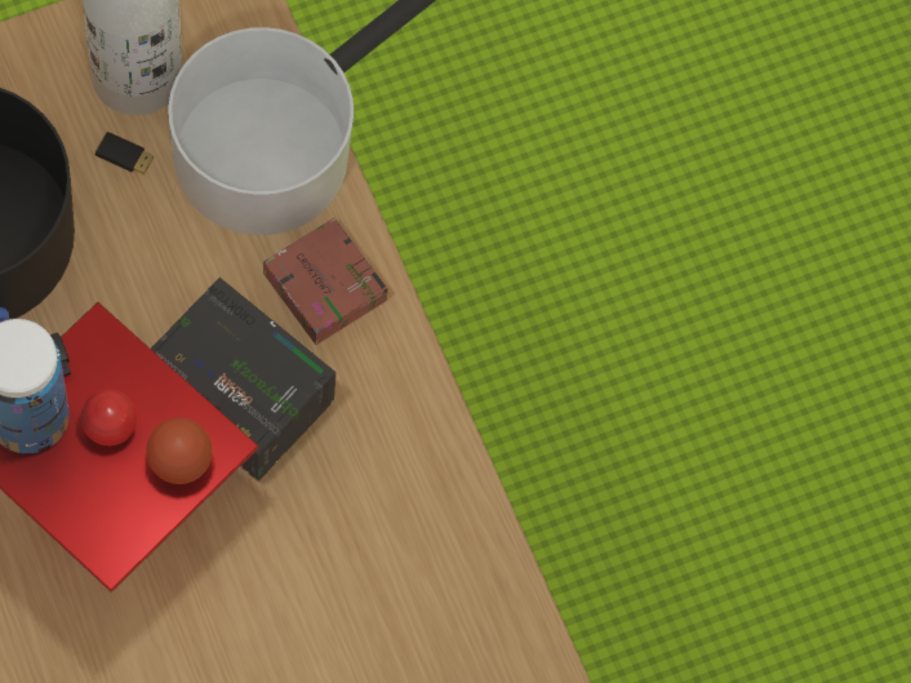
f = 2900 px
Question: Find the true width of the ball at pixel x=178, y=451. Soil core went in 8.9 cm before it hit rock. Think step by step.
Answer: Depth: about 246.0 cm
Edges: (146, 451), (212, 451)
Span in pixels = 212 - 146 = 66 px
True span = depth * span in pixels / focal length = 246.0 * 66 / 2900 = 5.6 cm
